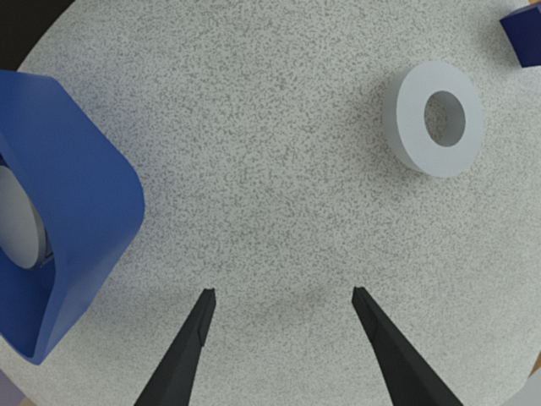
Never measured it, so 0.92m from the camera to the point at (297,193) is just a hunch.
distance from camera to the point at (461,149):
0.115m
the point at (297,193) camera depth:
0.143m
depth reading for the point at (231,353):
0.179m
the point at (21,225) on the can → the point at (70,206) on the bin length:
0.092m
